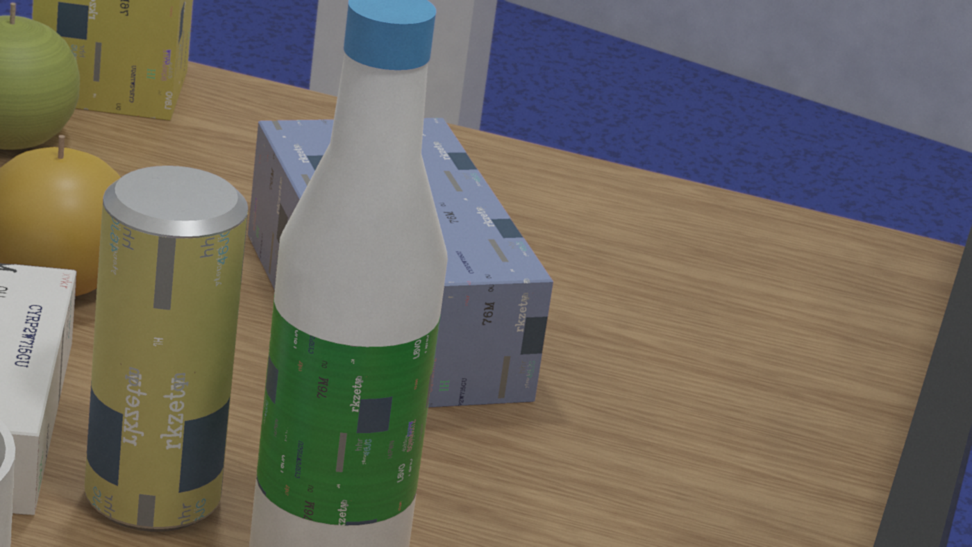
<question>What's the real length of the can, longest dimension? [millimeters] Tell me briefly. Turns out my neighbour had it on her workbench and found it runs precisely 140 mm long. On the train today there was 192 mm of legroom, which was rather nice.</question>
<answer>140 mm.</answer>
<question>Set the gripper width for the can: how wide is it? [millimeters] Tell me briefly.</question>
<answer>52 mm</answer>
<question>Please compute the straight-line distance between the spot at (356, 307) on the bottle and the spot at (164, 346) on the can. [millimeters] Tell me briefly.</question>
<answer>91 mm</answer>
